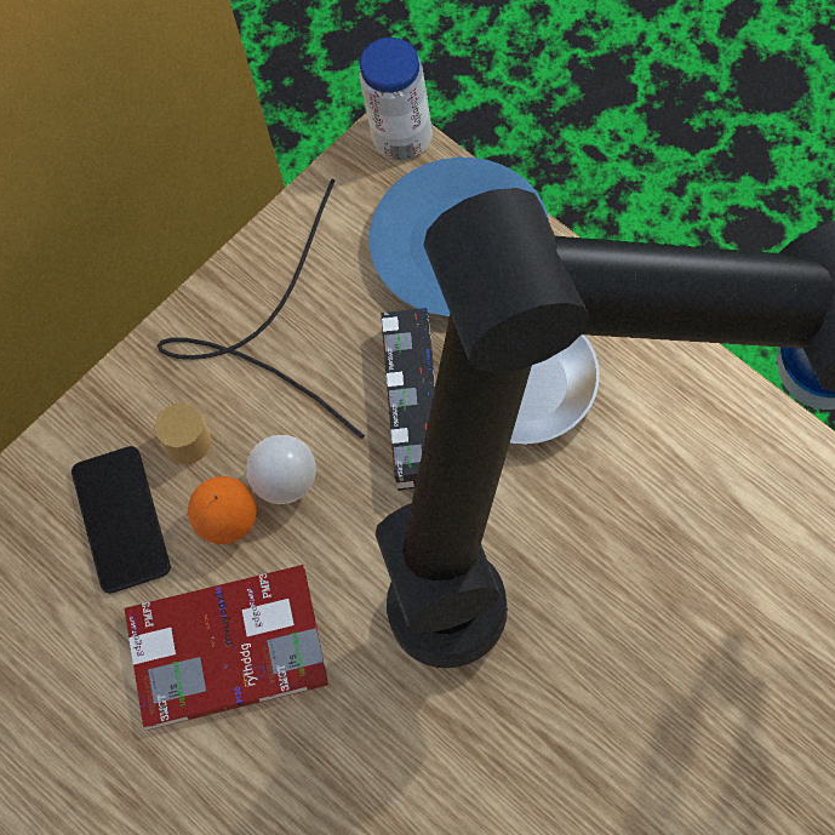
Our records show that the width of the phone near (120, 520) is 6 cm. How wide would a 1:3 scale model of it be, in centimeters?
Going by the figure you gave, it's 2 cm.

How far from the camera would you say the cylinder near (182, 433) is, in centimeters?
The cylinder near (182, 433) has a depth from the camera of 167 cm.

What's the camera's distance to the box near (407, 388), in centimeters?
The distance between the lens and the box near (407, 388) is 169 cm.

